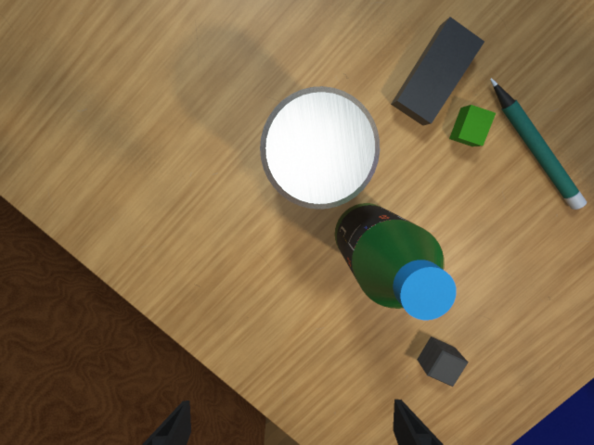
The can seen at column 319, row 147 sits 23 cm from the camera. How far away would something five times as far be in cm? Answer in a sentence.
It works out to 115 cm.
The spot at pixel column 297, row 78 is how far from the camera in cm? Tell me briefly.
33.8 cm from the camera.
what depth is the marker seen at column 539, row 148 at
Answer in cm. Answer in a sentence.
It's 34.4 cm away.
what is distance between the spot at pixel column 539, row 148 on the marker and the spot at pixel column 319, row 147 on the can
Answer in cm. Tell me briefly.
25.8 cm
